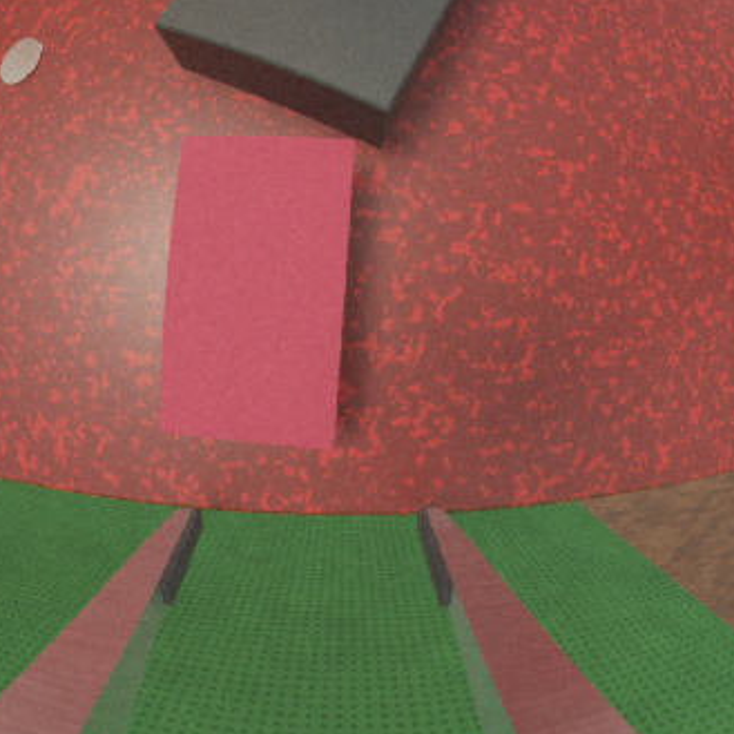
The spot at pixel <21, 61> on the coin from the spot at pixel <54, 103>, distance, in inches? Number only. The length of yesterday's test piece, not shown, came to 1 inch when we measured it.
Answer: 1.2
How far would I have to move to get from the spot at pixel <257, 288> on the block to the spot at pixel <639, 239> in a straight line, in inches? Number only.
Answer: 4.7
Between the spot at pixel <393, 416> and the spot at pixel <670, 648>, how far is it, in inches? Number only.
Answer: 23.9
